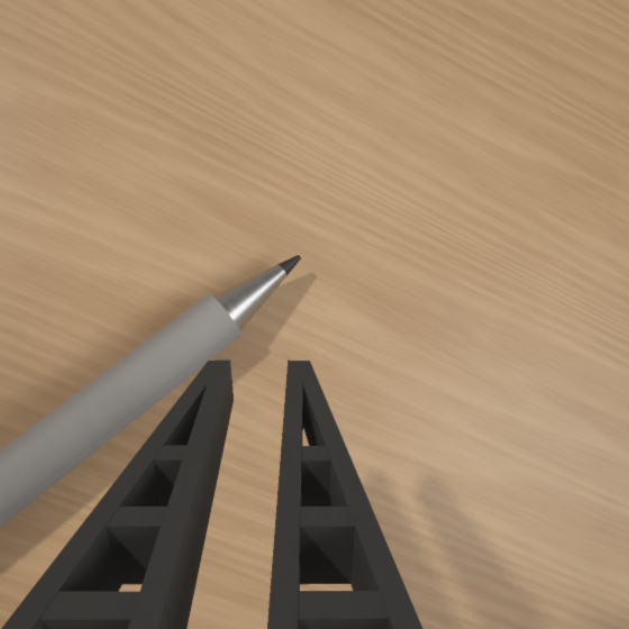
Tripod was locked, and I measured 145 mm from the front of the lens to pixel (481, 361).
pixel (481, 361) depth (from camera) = 145 mm
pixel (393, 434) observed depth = 136 mm
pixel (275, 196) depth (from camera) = 136 mm
